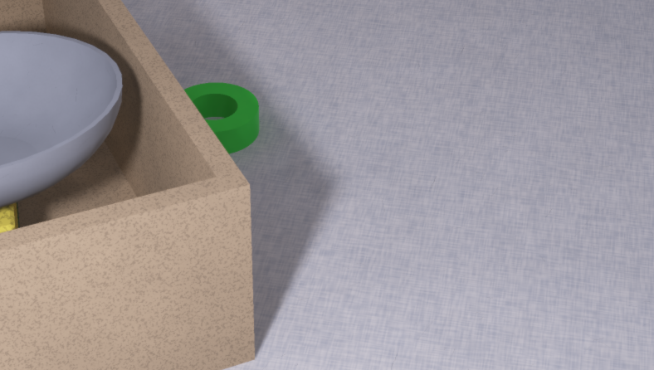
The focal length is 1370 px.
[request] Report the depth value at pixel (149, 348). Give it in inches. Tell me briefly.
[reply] Maybe 28 inches.
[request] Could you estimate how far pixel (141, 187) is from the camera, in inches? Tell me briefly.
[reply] It's roughly 33.3 inches from the lens.
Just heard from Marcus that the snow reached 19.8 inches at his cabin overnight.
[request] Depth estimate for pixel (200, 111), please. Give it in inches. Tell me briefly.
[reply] Somewhere near 36.8 inches.
